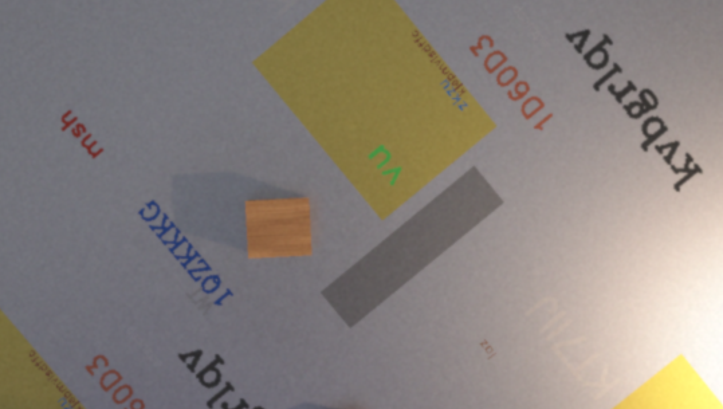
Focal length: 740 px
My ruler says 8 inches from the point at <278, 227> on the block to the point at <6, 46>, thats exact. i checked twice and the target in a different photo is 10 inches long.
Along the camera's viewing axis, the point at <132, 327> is 18 inches out.
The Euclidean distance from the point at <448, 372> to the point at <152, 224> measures 8 inches.
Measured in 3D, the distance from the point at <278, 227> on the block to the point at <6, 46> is 8 inches.
